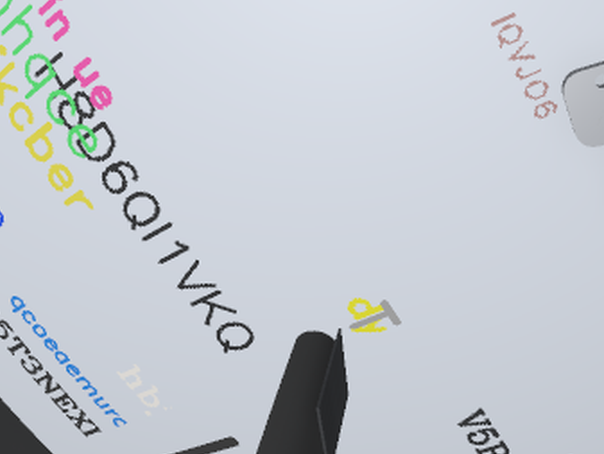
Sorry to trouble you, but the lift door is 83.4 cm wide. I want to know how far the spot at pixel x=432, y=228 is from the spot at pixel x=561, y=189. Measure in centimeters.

4.2

